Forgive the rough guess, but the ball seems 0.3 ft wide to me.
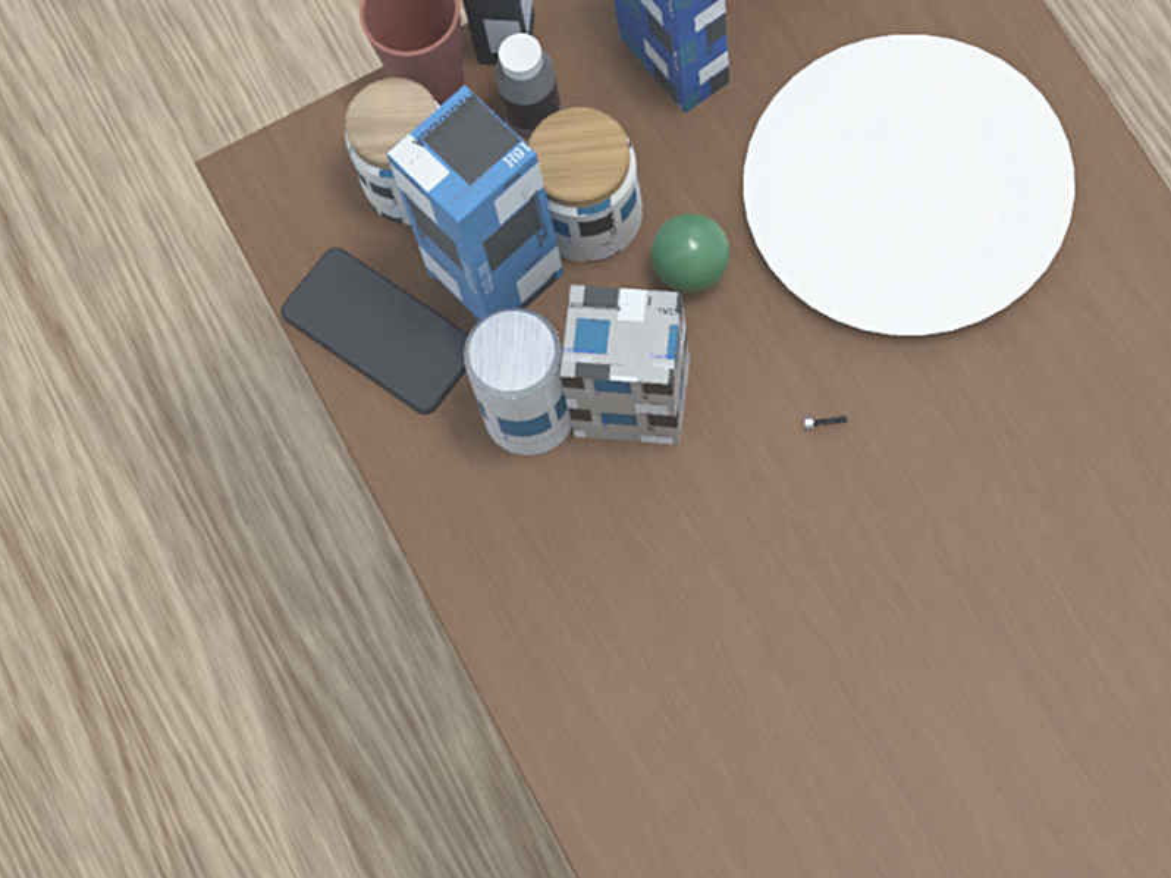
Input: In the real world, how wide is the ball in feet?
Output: 0.2
